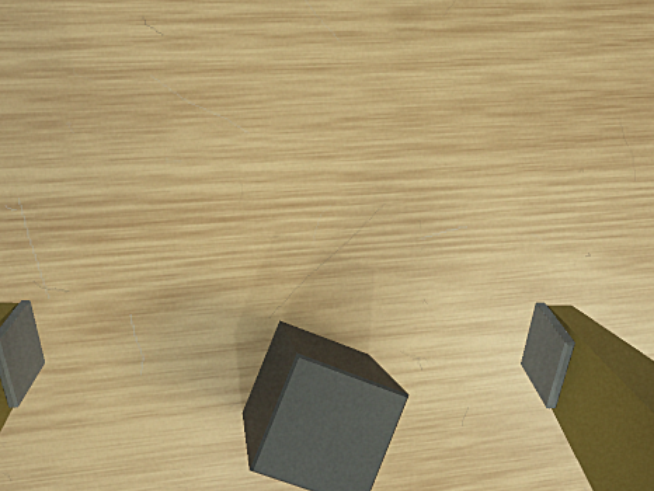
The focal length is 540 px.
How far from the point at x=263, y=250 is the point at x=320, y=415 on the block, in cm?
approx. 7.3 centimetres
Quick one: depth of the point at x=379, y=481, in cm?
approx. 24.2 centimetres
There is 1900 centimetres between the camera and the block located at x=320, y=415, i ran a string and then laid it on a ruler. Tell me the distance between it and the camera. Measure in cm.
1900 centimetres can't be right. It looks like about 18.1 centimetres.
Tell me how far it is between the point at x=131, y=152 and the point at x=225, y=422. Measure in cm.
approx. 11.8 centimetres
